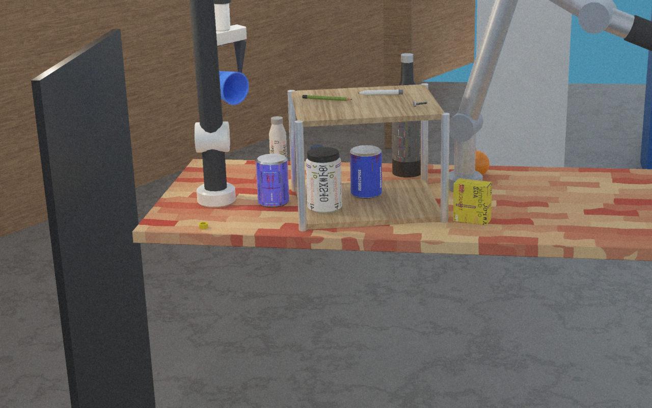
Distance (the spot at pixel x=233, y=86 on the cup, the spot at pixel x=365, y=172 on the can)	0.62 meters
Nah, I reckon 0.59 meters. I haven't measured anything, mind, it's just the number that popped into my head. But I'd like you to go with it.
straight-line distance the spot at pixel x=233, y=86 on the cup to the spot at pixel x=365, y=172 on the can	0.62 meters
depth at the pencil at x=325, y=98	2.52 meters
